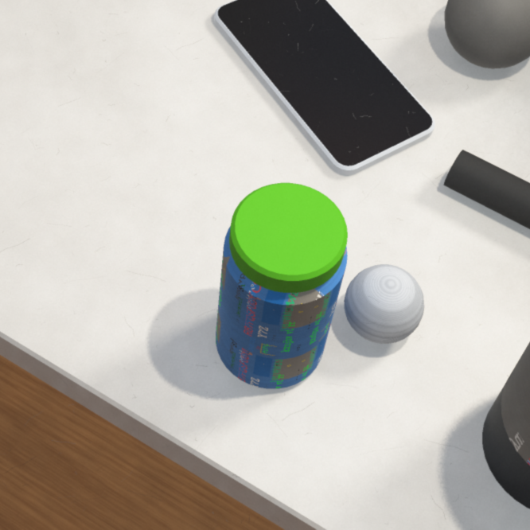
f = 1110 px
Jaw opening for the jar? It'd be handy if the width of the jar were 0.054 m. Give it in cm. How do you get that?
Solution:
Distance ≈ 53.3 cm
Edges: (221, 271), (336, 300)
Span in the image = √((336 − 221)² + (300 − 271)²) = 119 px
True span = distance × span in the image ÷ focal length = 53.3 × 119 ÷ 1110 = 5.7 cm
